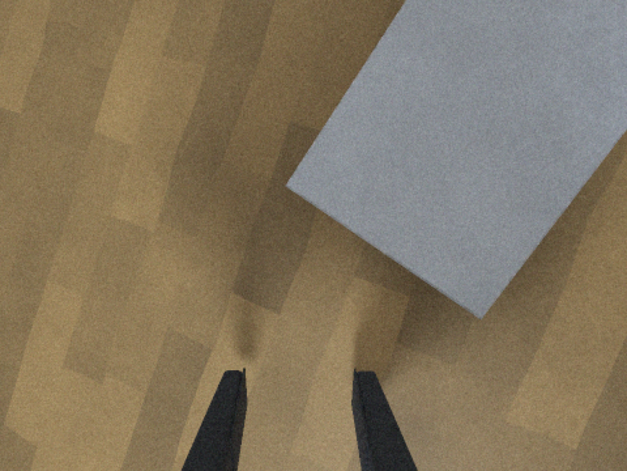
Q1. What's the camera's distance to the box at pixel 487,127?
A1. 12.7 cm

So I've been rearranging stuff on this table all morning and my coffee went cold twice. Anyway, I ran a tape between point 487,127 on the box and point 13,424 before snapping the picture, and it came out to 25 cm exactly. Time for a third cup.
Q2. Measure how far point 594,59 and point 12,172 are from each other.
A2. 24.8 cm

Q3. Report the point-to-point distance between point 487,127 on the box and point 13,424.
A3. 25 cm

